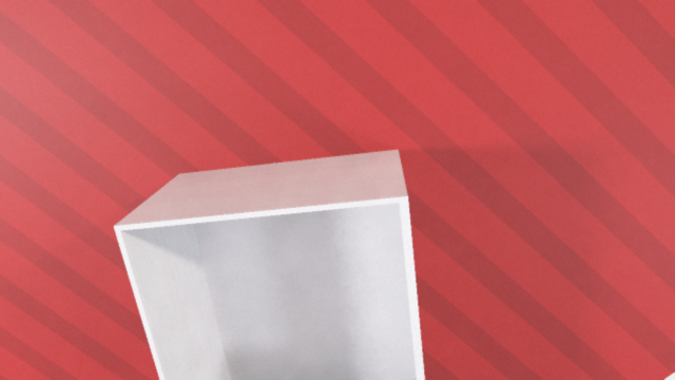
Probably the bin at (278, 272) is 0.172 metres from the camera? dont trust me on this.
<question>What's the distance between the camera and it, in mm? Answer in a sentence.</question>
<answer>The depth is 263 mm.</answer>
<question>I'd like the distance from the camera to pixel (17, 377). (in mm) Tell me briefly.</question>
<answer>Approximately 302 mm.</answer>
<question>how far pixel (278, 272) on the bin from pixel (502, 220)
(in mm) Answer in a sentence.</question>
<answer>They're about 120 mm apart.</answer>
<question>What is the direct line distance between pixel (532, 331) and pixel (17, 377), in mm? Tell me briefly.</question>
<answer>About 310 mm apart.</answer>
